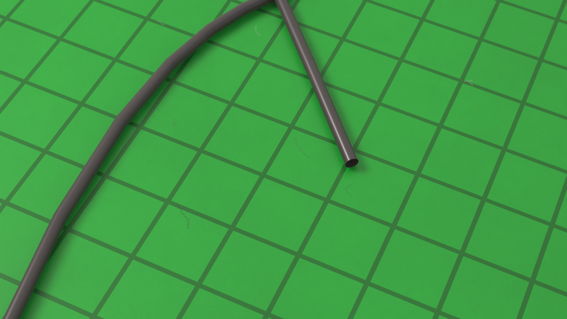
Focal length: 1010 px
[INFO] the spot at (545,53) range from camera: 42.8 cm.
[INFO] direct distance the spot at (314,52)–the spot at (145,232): 11.2 cm.
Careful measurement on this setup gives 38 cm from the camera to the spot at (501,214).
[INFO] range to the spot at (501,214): 38 cm.
